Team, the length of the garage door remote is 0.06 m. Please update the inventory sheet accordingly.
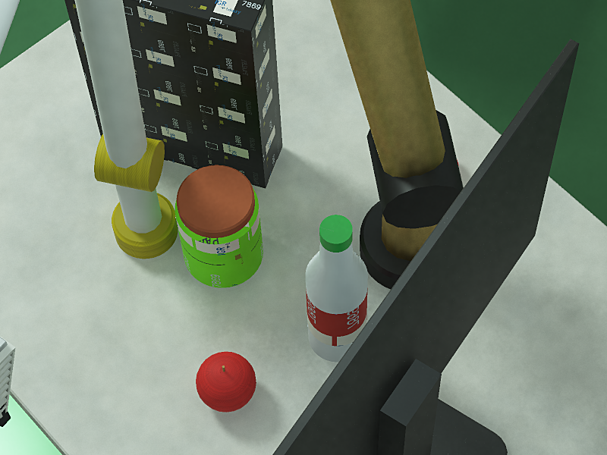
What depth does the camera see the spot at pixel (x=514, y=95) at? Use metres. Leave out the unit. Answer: 2.73
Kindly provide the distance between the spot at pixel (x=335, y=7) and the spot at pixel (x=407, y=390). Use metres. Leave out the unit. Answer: 0.32
